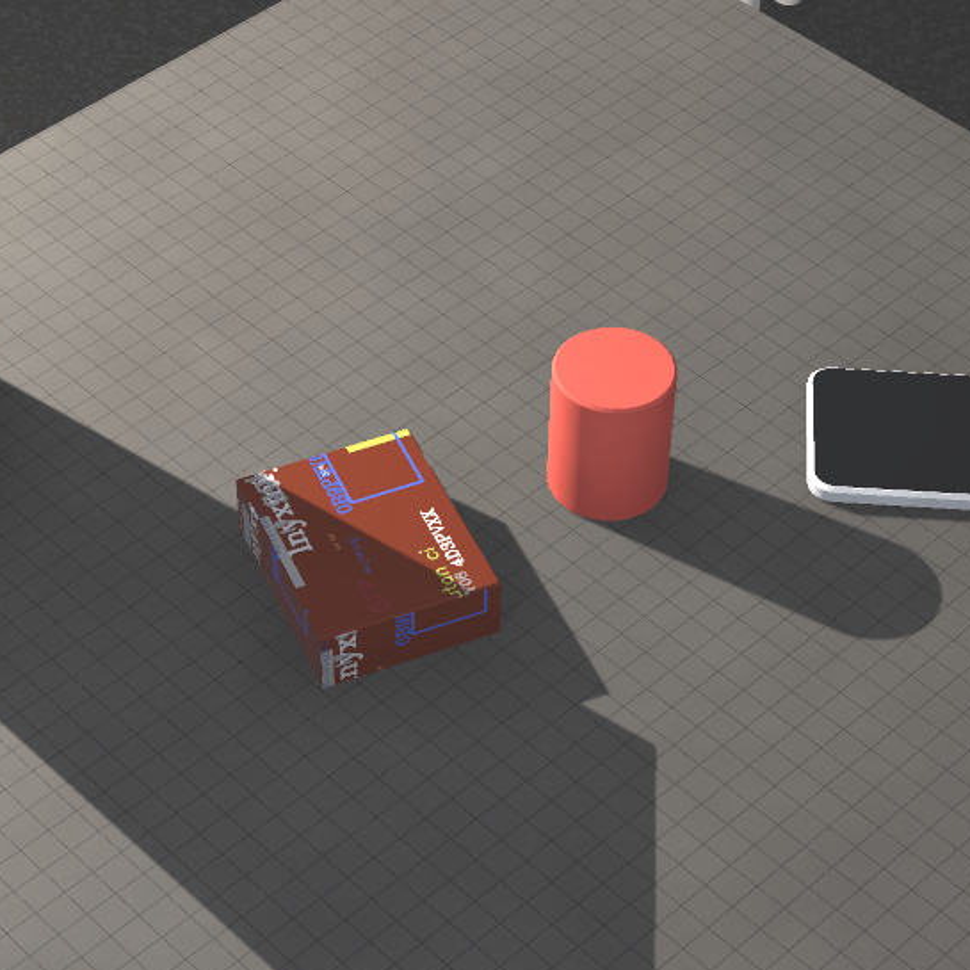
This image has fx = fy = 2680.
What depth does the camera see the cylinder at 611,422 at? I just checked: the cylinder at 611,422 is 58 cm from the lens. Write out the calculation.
Depth = 58.0 cm (given)
Answer: 58.0 cm
